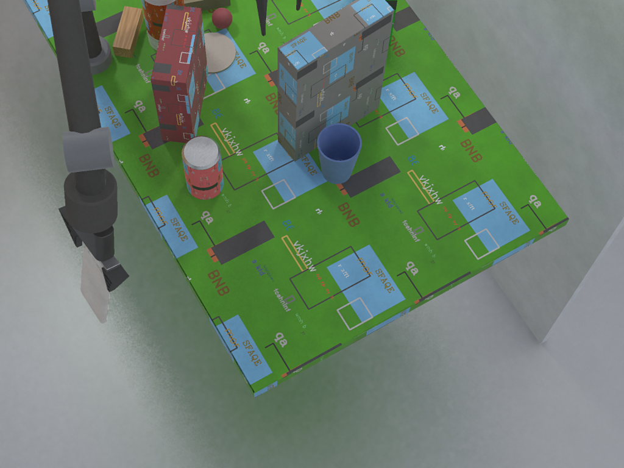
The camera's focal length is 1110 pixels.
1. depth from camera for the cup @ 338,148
1.99m
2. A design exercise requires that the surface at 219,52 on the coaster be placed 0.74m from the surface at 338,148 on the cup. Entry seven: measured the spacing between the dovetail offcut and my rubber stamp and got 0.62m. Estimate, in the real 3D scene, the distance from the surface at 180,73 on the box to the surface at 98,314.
0.42m
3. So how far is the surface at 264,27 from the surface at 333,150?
0.29m
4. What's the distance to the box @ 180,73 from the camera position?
1.84m
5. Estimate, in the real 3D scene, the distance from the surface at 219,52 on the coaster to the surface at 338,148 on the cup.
0.32m
